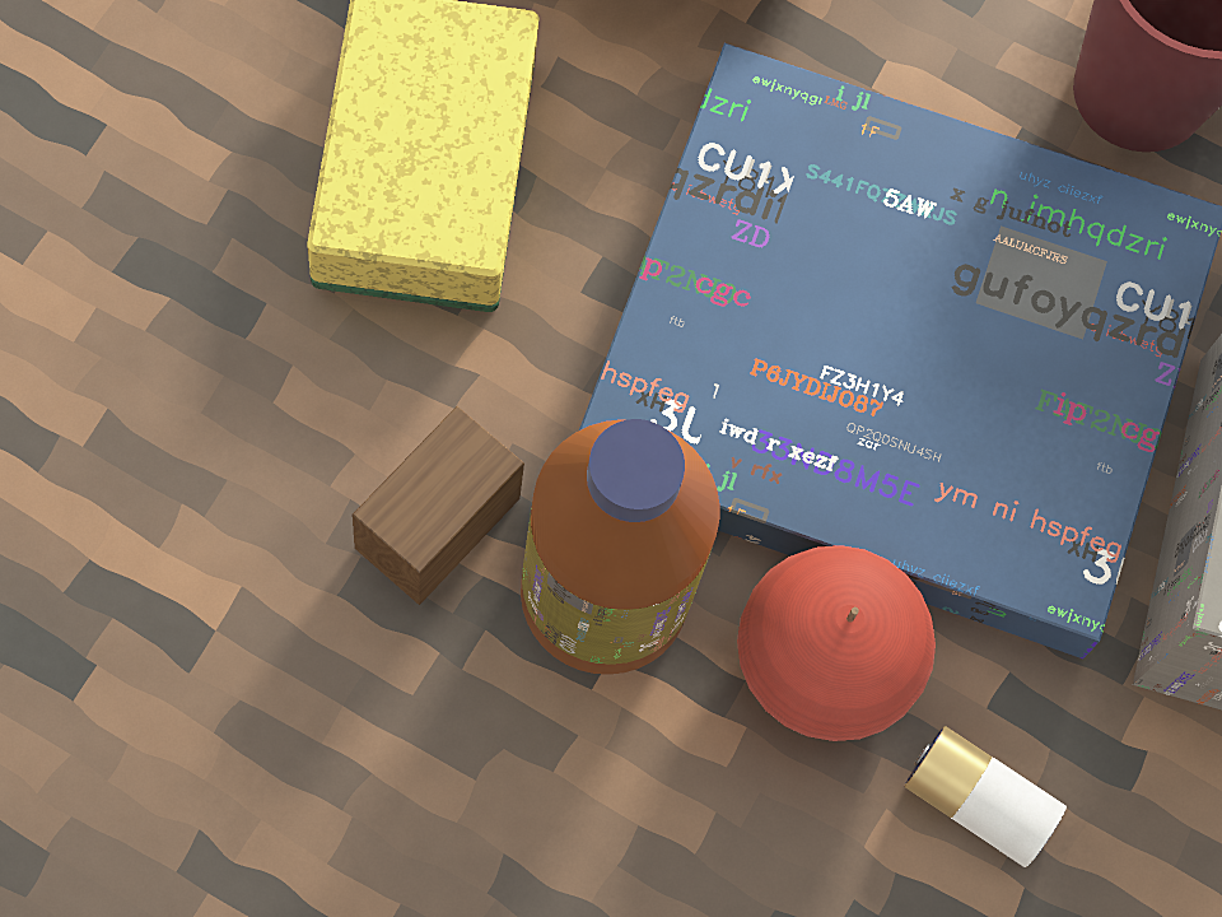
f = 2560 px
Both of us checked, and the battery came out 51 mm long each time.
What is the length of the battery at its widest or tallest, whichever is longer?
51 mm
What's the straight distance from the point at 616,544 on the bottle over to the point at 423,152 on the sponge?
204 mm
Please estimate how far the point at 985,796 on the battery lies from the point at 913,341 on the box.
169 mm
